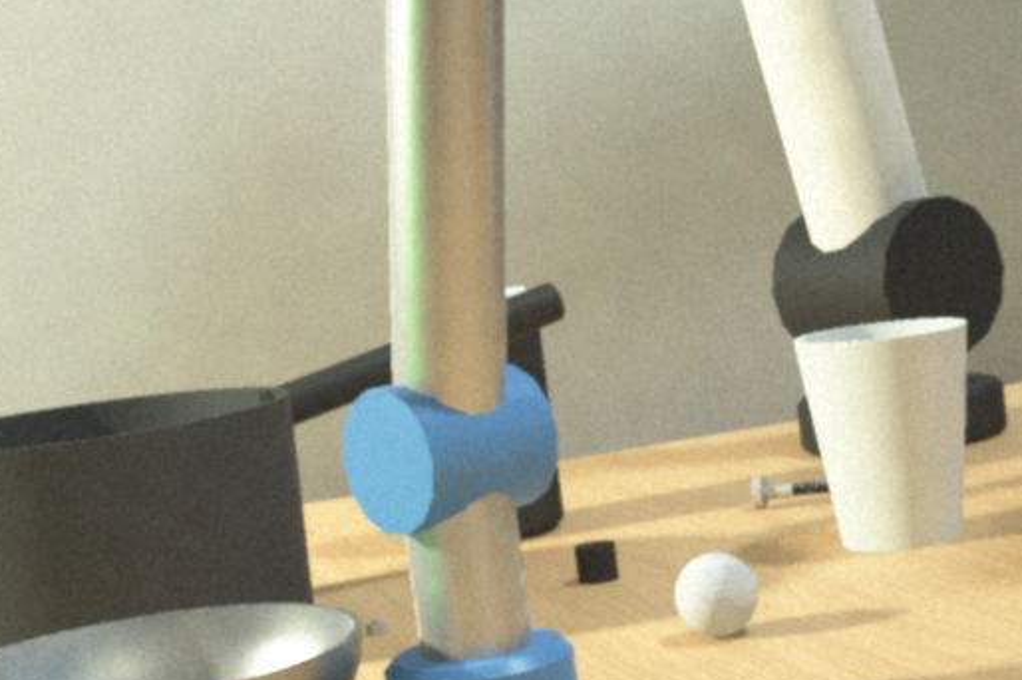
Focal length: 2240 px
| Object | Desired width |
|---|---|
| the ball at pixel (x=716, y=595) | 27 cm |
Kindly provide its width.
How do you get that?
Depth ≈ 95.3 cm
Edge pixels: (677, 594), (756, 594)
Apparent span = 756 - 677 = 79 px
True span = depth · apparent span / focal length = 95.3 · 79 / 2240 = 3.4 cm
